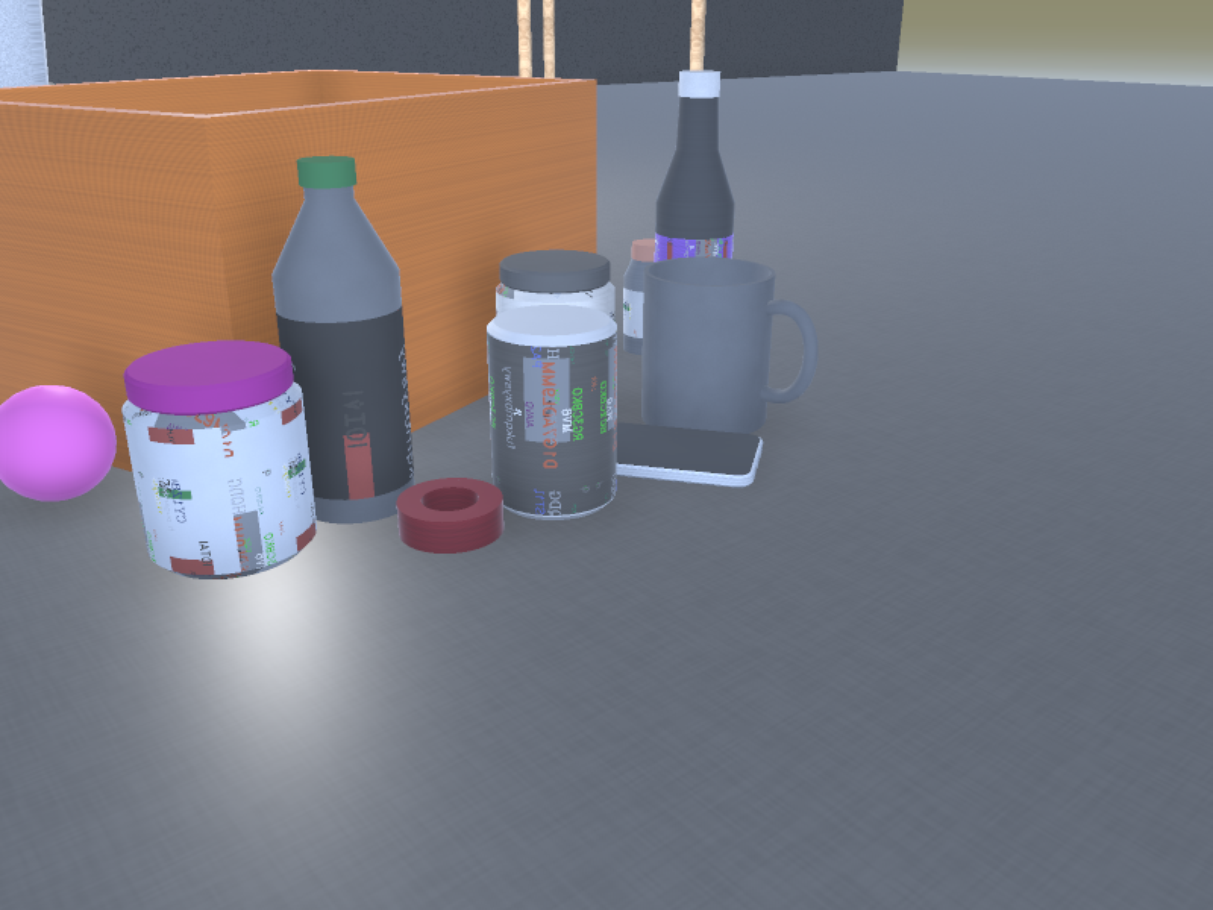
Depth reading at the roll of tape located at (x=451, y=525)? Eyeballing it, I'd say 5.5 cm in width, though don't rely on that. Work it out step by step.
True size: about 5.6 cm
Edge pixels: (398, 515), (502, 515)
Size in the image = 502 - 398 = 104 px
Focal length: about 1070 px
Distance from the camera = focal length * true size / size in the image = 1070 * 5.6 / 104 = 57.6 cm
